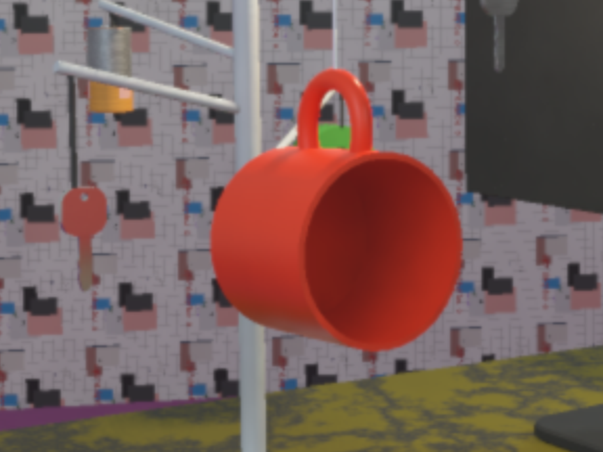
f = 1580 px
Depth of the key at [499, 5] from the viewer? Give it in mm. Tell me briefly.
Depth: 863 mm.

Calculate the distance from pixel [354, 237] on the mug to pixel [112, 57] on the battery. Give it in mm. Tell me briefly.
Close to 236 mm.

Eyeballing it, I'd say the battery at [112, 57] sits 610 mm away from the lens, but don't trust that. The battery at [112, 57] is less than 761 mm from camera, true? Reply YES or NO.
NO

